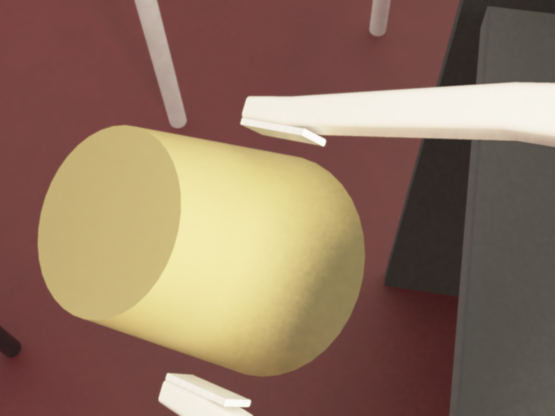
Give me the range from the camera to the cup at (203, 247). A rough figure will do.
22 cm.
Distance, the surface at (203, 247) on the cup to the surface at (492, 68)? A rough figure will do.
38 cm.
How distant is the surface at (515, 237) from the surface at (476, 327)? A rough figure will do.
6 cm.
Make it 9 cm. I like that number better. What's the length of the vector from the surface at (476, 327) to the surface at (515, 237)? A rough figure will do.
6 cm.
